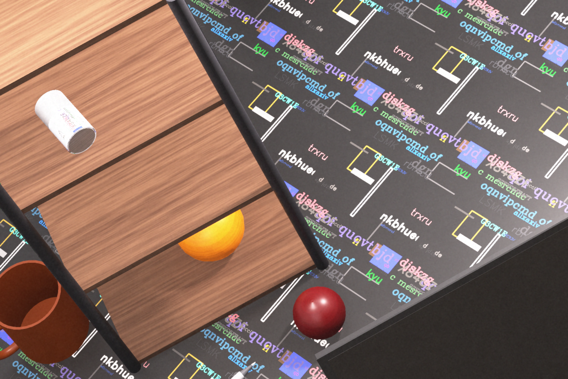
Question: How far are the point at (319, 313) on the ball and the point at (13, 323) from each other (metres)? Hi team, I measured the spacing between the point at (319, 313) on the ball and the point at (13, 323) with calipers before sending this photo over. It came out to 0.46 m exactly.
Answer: 0.46

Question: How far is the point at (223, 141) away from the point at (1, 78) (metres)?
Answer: 0.48

